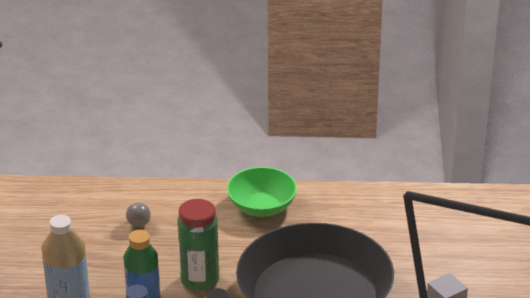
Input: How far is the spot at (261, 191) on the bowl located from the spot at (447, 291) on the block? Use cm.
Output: 40
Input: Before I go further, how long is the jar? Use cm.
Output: 14
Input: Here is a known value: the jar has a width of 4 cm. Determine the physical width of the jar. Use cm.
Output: 4
